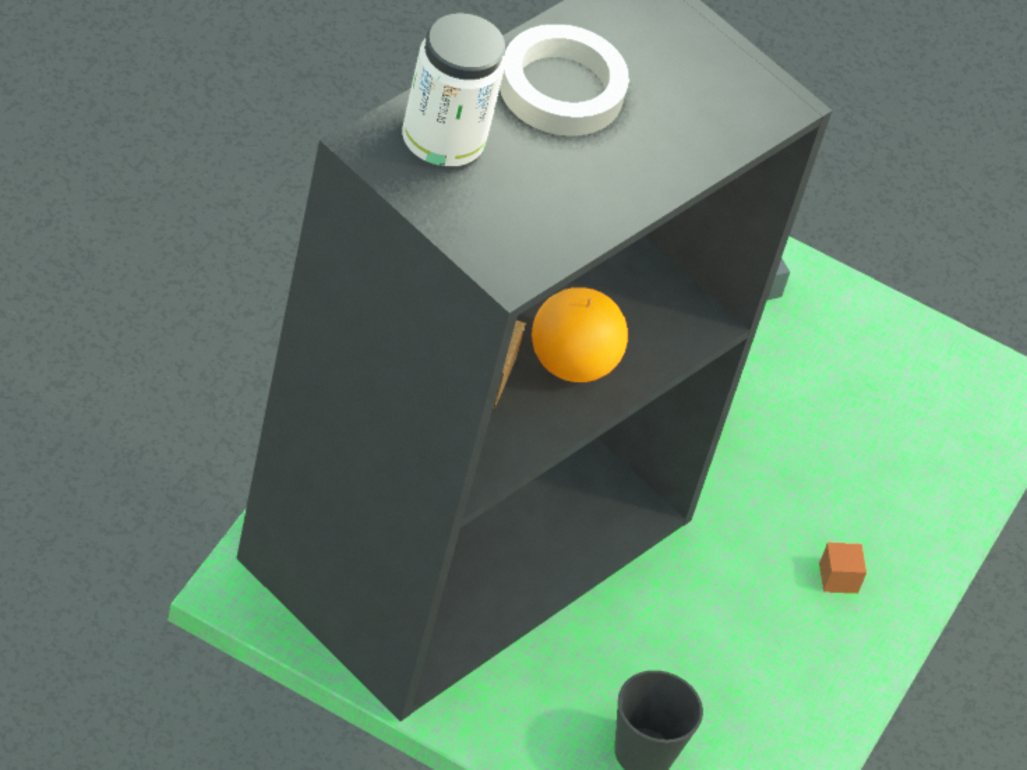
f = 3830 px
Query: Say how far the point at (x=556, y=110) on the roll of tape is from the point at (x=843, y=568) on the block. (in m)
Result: 0.68 m.
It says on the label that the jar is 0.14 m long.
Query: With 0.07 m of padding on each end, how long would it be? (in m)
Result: 0.28 m.
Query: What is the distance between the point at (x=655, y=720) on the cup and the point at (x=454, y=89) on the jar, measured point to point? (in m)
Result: 0.8 m.
